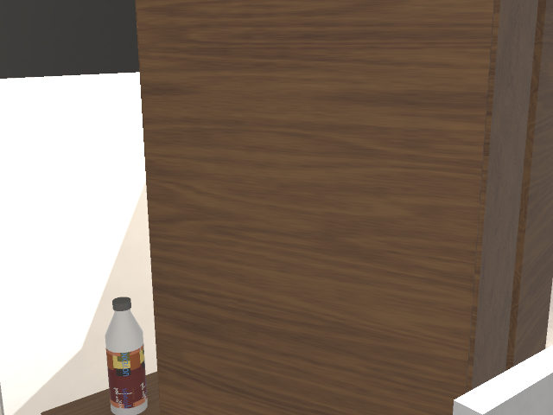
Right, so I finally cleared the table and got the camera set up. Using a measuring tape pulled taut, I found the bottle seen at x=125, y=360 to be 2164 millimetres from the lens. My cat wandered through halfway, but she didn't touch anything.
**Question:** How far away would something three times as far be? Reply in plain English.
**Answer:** That would be 6492 millimetres.

